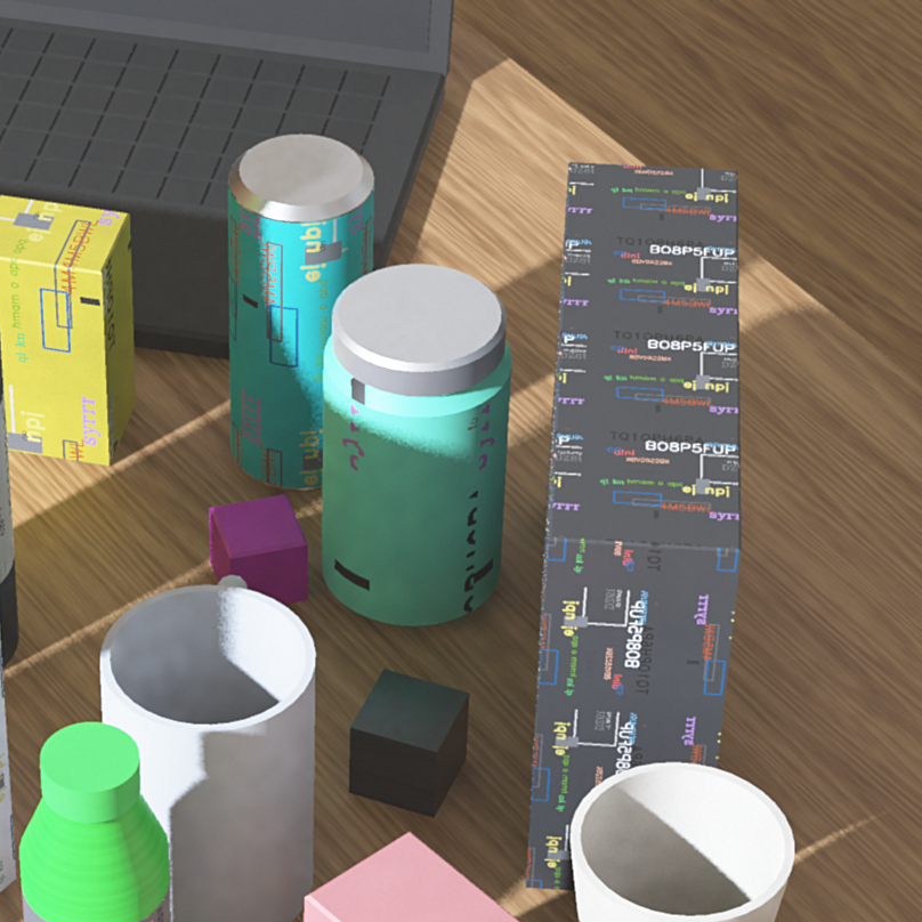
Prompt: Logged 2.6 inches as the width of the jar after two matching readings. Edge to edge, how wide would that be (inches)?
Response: 2.6 inches

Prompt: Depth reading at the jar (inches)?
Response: 49.9 inches

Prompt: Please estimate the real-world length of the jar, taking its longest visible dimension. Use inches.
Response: 5.3 inches

